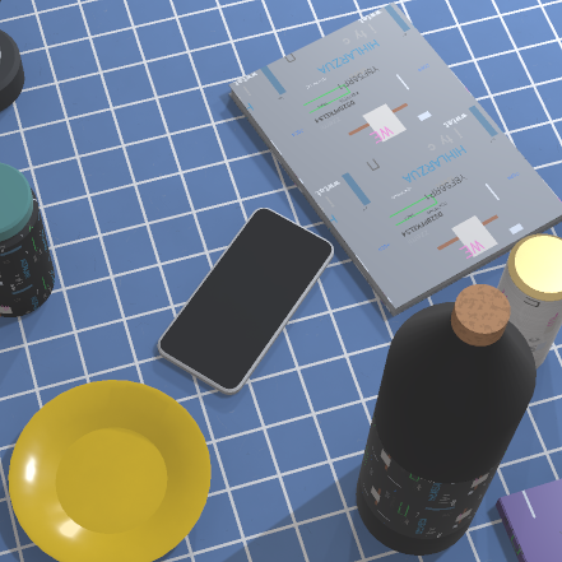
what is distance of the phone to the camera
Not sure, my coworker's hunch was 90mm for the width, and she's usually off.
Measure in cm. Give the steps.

Physical span ≈ 7.5 cm
Edge pixels: (208, 273), (284, 326)
Apparent span = √((284 − 208)² + (326 − 273)²) = 93 px
Focal length ≈ 1390 px
Depth = focal length × physical span ÷ apparent span = 1390 × 7.5 ÷ 93 = 112.1 cm
